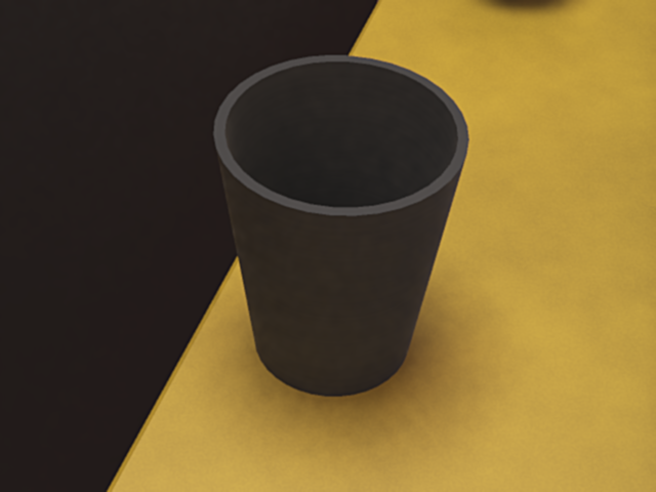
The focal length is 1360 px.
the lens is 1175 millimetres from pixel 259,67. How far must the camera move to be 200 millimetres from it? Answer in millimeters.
975 millimetres
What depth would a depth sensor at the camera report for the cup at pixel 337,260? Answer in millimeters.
277 millimetres
